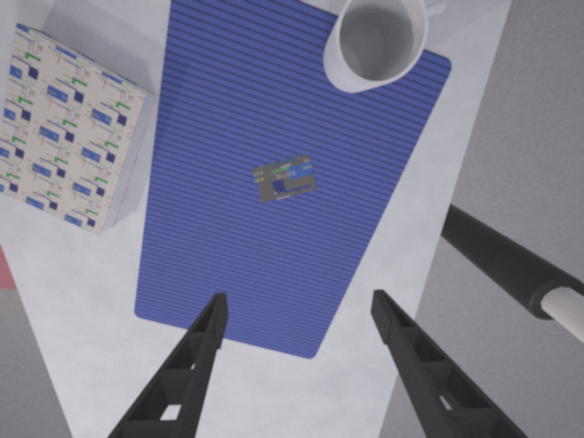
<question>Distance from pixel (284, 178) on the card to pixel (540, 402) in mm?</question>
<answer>2603 mm</answer>
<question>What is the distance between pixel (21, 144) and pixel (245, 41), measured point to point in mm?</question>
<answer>322 mm</answer>
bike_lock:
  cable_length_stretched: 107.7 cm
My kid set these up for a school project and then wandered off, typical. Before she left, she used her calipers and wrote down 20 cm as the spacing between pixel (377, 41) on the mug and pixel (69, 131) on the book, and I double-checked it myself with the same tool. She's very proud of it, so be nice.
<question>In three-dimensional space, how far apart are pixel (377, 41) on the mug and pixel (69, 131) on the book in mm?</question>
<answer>200 mm</answer>
